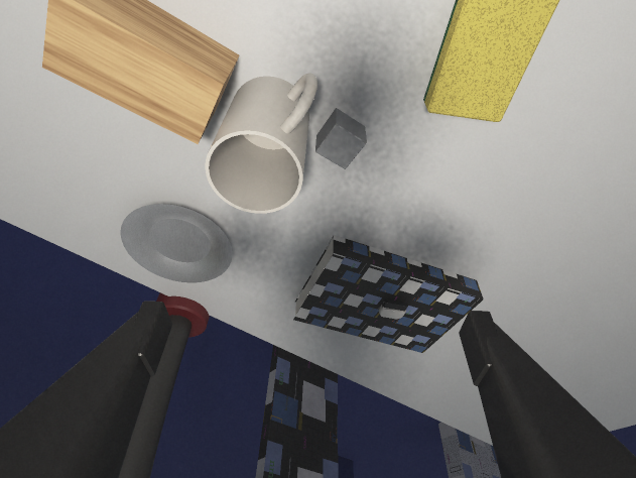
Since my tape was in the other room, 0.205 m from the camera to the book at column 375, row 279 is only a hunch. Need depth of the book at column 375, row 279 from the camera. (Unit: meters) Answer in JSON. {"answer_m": 0.513}
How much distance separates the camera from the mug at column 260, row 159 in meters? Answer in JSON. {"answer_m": 0.401}
